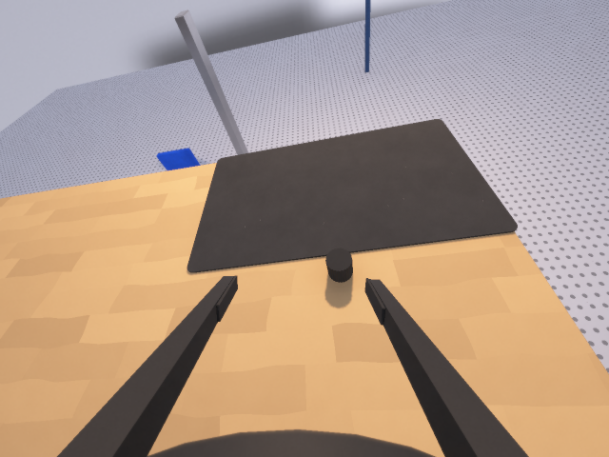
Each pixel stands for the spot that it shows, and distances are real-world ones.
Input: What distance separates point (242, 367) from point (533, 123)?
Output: 234.1 centimeters
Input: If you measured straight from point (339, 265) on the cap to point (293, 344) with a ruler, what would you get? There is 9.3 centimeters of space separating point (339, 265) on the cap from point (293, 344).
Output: 9.3 centimeters
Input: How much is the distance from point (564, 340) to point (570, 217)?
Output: 154.8 centimeters
